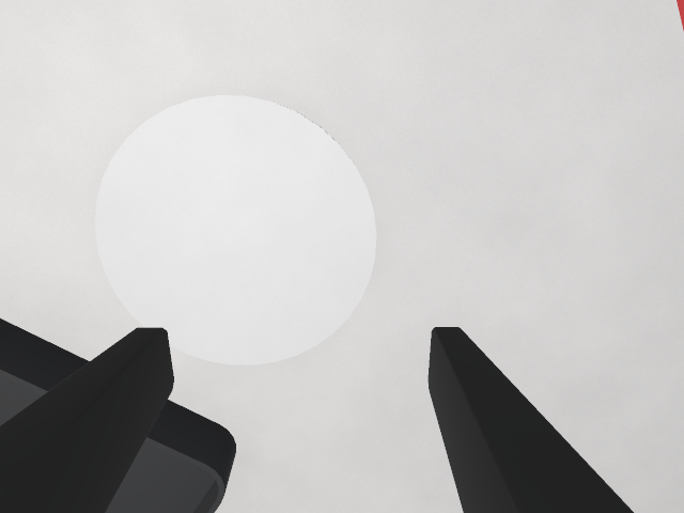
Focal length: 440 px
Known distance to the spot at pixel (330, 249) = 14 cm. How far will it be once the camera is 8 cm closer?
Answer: 6 cm
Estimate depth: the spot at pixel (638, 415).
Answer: 16.7 cm
